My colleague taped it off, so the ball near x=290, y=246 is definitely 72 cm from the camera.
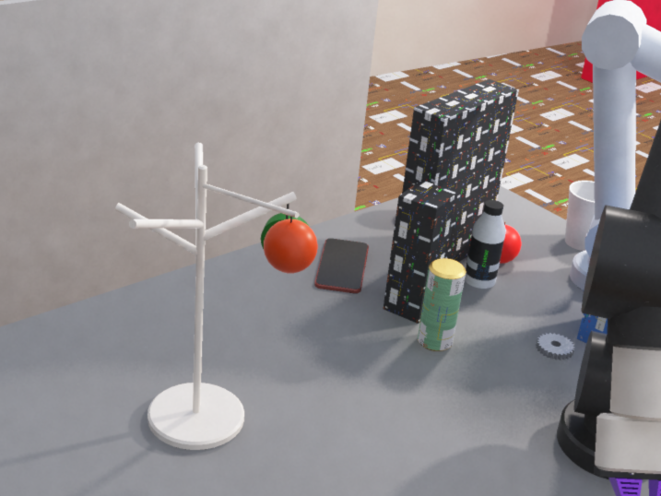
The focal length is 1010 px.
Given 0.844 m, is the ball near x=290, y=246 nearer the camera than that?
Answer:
yes
